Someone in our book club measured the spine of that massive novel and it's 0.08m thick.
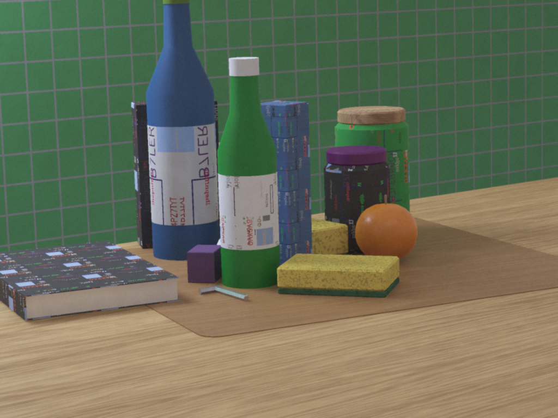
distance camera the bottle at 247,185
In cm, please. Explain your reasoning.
Actual size ≈ 23.3 cm
Edge pixels: (243, 57), (251, 288)
Size in pixels = √((251 - 243)² + (288 - 57)²) = 231 px
Focal length ≈ 1440 px
Depth = focal length · actual size / size in pixels = 1440 · 23.3 / 231 = 145.2 cm
